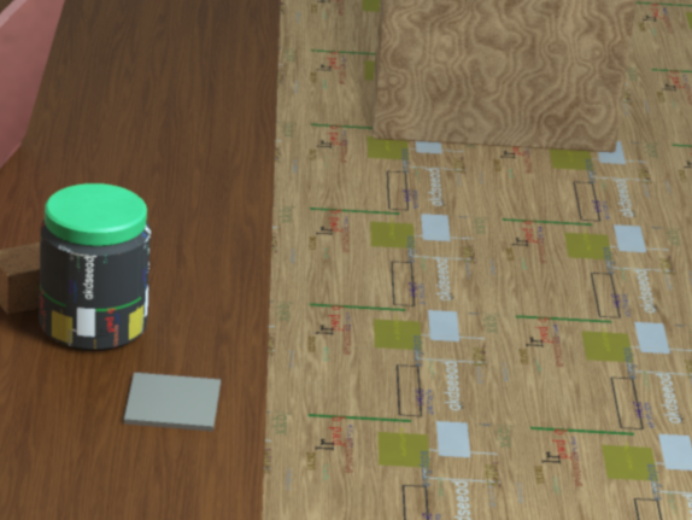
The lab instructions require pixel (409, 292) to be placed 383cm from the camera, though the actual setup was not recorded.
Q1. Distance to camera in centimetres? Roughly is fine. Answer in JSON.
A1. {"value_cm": 375}

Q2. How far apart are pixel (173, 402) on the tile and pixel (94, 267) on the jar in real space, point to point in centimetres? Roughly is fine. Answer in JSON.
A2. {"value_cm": 12}

